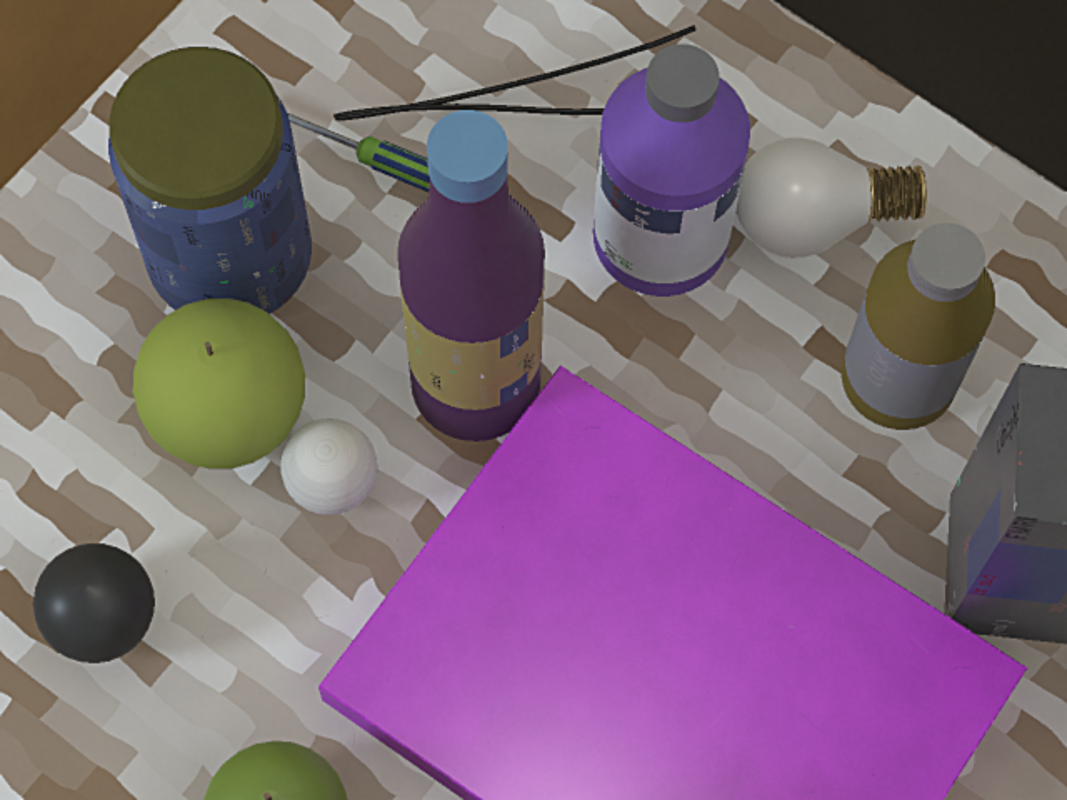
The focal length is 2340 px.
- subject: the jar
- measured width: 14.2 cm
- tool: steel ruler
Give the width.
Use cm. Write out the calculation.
Real size = 14.2 cm (your figure)
So the width is 14.2 cm.
